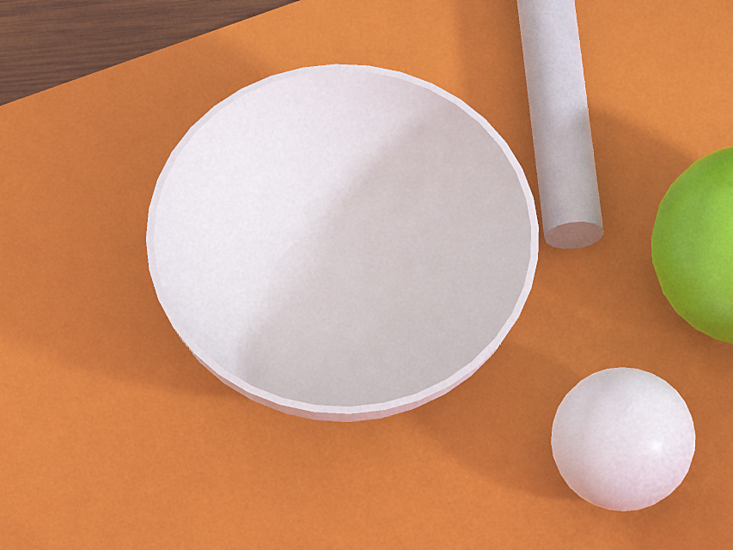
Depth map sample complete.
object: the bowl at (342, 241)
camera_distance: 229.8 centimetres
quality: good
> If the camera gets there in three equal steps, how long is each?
76.6 centimetres.
